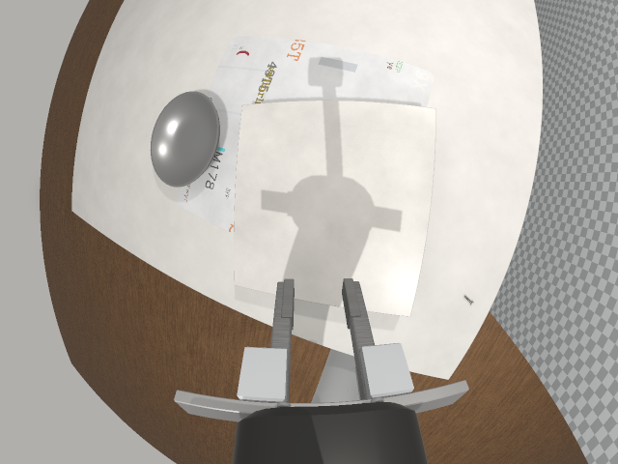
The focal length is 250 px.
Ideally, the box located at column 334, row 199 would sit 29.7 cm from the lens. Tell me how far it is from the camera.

24.2 cm

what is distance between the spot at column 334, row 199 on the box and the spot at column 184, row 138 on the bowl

25.8 cm

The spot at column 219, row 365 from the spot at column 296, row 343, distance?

64.3 cm

